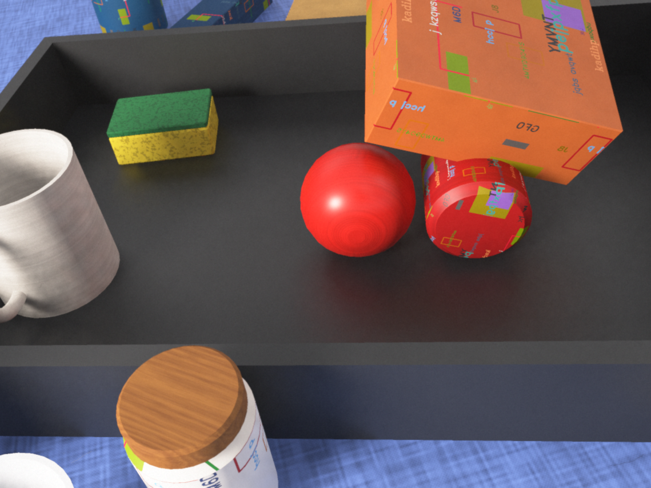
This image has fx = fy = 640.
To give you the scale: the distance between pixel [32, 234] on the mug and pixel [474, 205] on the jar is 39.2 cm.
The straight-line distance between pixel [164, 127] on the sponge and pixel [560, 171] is 45 cm.
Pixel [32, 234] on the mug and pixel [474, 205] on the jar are 39.2 cm apart.
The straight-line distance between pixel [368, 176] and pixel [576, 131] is 18.2 cm.
